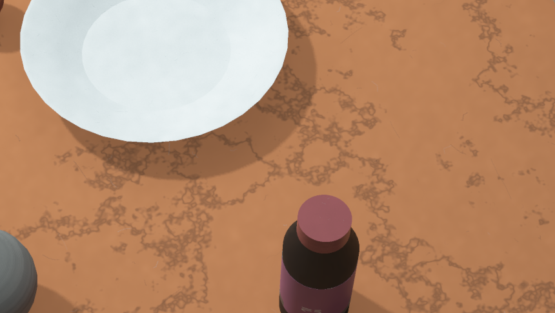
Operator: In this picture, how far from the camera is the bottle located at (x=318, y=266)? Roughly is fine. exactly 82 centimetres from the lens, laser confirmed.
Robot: 82 centimetres.
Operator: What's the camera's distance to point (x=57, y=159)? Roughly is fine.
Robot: 99 centimetres.
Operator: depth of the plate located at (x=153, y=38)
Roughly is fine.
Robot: 106 centimetres.
